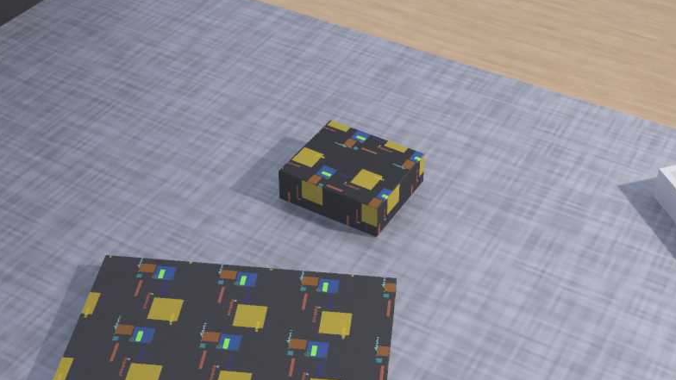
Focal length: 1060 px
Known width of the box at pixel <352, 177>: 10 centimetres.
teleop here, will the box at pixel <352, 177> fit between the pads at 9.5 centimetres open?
no
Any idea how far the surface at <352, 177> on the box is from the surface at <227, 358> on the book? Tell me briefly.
It comes to 19.4 centimetres.
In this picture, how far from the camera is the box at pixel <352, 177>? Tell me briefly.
It's 85.8 centimetres away.
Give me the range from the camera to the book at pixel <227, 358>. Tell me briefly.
The depth is 72.3 centimetres.
